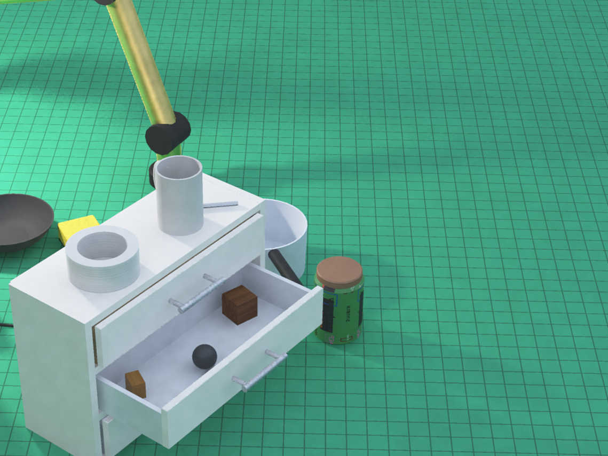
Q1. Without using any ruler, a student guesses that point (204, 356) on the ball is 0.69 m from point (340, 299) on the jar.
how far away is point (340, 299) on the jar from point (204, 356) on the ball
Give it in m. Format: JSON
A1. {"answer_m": 0.3}

